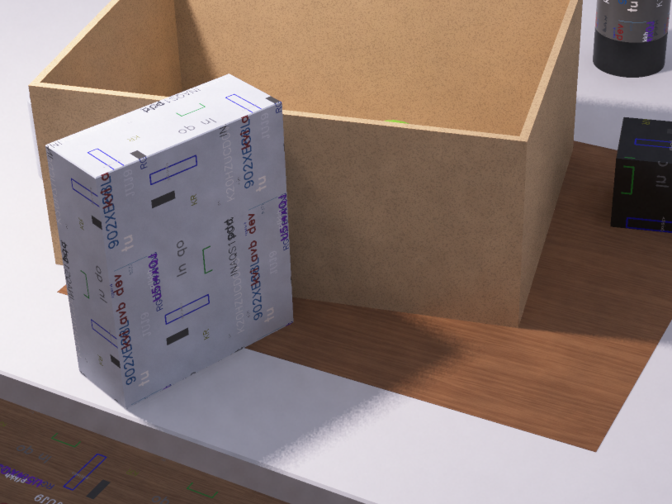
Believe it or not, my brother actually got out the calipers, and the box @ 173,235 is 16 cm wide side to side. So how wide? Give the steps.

True size = 16.0 cm (as stated)
Answer: 16.0 cm
